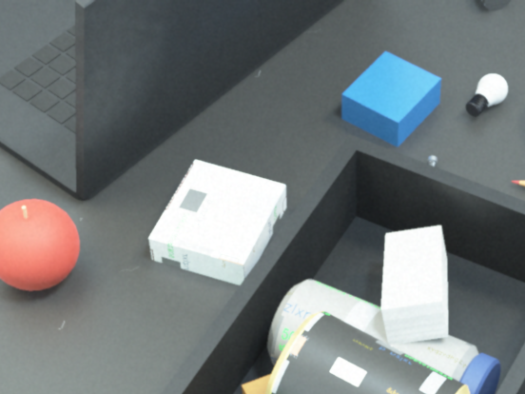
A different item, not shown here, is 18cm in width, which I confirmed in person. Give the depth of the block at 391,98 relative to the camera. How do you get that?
True span ~ 6.2 cm
Edge pixels: (356, 80), (426, 116)
Apparent span = sqrt((426 - 356)**2 + (116 - 80)**2) = 79 px
Focal length ~ 1620 px
Distance = focal length * true span / apparent span = 1620 * 6.2 / 79 = 127.1 cm
